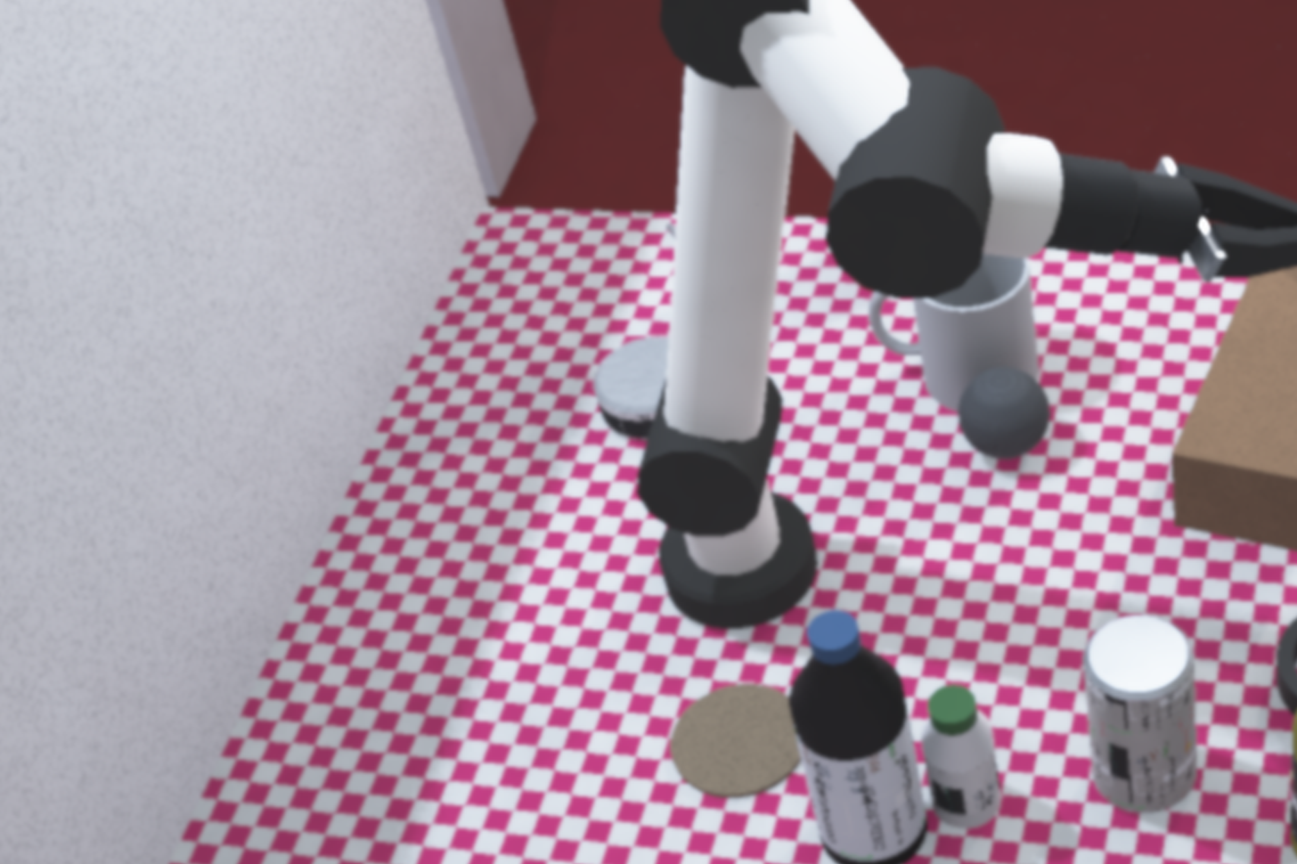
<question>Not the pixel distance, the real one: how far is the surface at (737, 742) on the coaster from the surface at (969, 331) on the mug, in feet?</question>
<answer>1.2 feet</answer>
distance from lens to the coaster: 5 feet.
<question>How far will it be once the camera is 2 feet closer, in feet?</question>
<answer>3 feet</answer>
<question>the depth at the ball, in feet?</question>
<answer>5.3 feet</answer>
